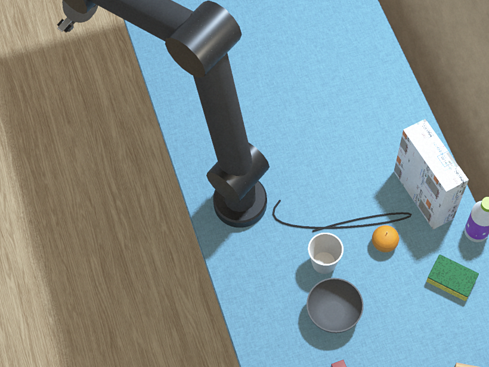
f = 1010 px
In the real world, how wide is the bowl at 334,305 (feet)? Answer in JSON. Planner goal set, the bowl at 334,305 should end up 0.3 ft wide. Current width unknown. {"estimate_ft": 0.4}
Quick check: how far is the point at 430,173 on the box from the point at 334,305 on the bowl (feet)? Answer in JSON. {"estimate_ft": 1.2}
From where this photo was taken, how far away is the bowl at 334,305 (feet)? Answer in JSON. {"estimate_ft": 7.3}
